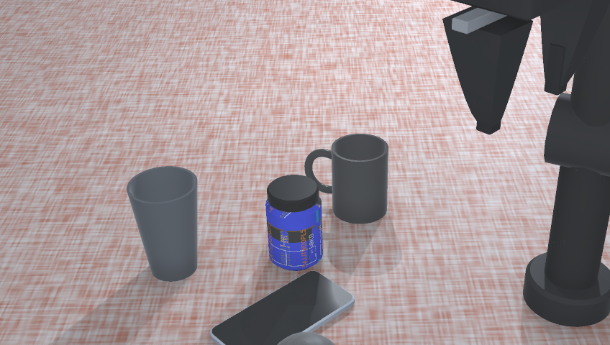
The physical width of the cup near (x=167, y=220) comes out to 63 mm.
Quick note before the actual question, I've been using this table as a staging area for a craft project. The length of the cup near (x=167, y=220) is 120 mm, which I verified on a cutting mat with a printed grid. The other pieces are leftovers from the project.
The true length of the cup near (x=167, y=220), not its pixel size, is 120 mm.
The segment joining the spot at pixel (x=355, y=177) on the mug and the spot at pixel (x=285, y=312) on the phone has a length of 186 mm.
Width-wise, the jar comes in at 57 mm.
